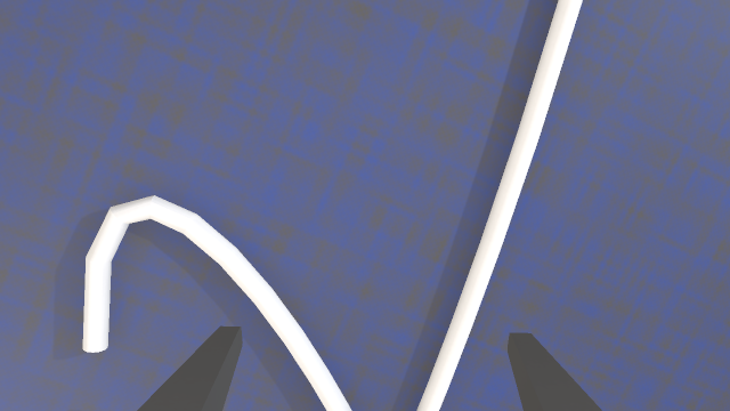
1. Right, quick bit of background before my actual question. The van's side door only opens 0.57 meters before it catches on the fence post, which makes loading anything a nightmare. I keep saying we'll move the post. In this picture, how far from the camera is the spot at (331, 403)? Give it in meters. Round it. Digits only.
0.17
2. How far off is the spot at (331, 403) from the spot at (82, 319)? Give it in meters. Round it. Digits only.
0.08
